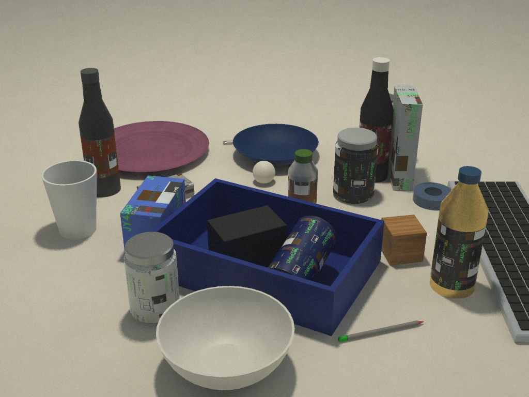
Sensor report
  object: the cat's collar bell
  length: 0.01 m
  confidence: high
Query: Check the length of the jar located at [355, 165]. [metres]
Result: My estimate is 0.13 m.
